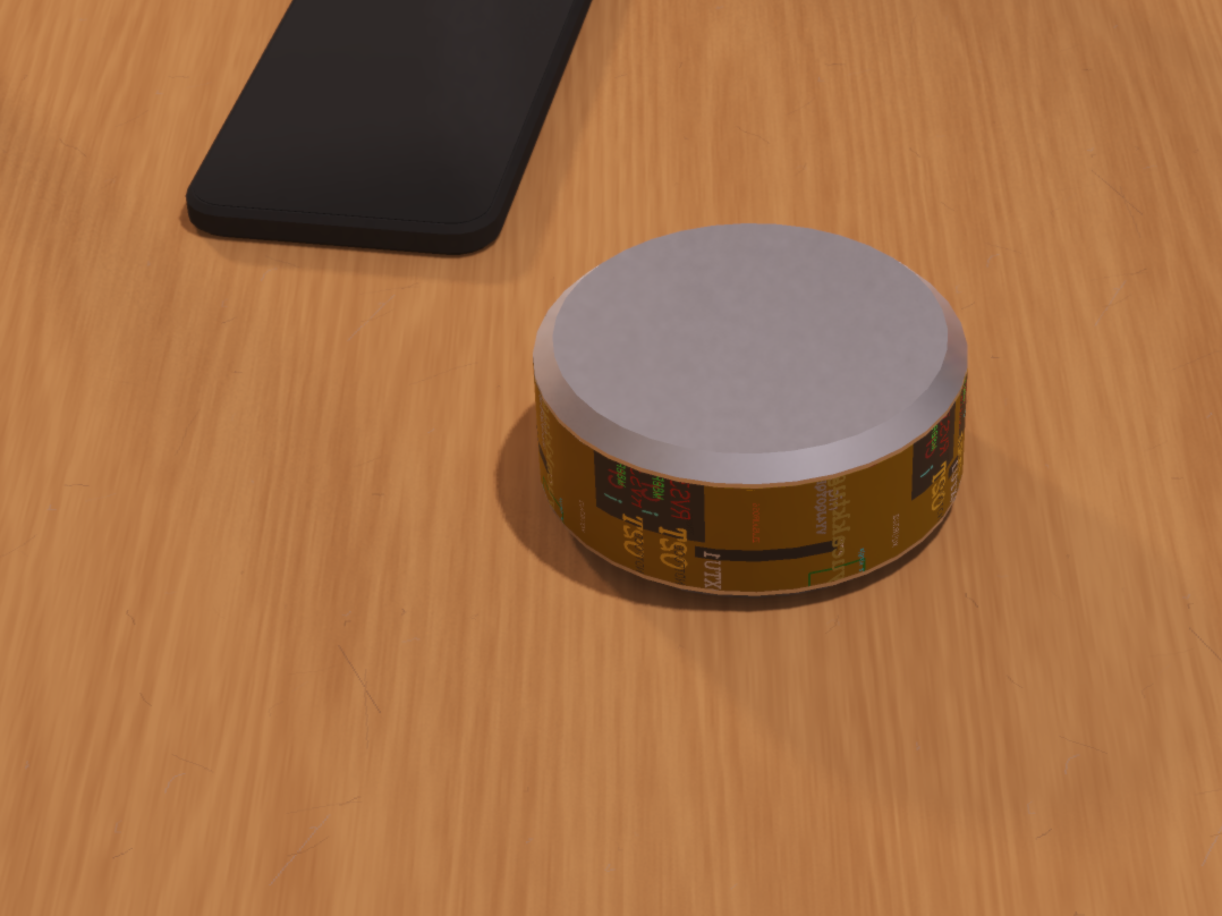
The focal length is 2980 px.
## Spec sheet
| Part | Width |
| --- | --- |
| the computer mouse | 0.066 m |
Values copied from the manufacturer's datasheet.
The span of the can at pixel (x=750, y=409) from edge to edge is 0.082 m.
